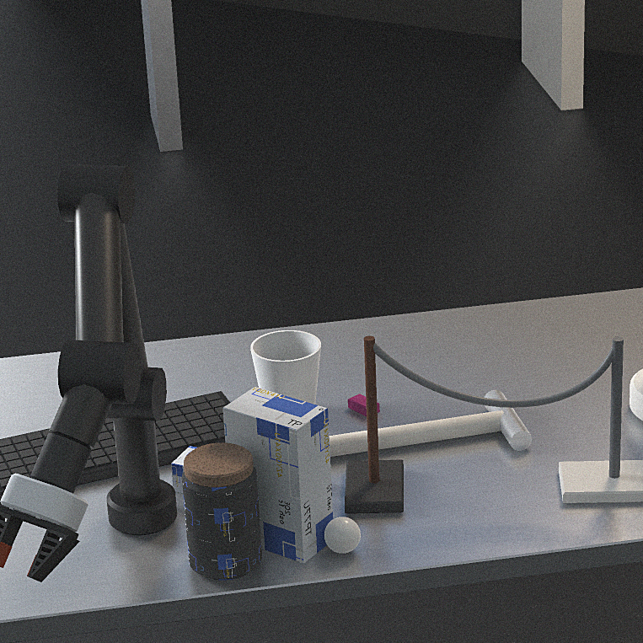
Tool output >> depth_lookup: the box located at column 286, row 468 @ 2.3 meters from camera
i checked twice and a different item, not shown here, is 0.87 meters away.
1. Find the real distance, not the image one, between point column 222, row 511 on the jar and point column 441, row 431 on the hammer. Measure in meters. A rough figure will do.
approx. 0.4 meters
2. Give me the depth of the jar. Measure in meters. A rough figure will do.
approx. 2.3 meters
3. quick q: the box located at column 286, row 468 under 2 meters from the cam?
no
